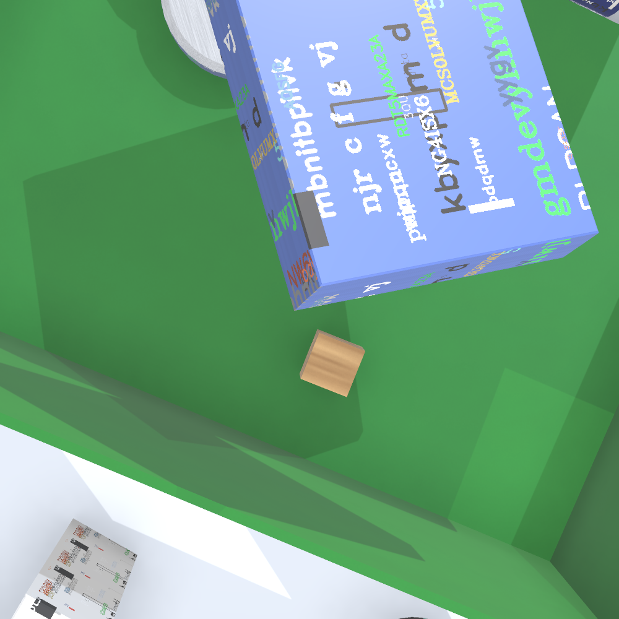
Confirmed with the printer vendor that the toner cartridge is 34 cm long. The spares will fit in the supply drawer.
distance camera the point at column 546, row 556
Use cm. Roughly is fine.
83 cm.
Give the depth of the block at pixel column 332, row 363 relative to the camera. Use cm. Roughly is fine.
Estimated at 79 cm.
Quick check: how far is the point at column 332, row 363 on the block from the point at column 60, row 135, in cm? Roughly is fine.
I get 19 cm.
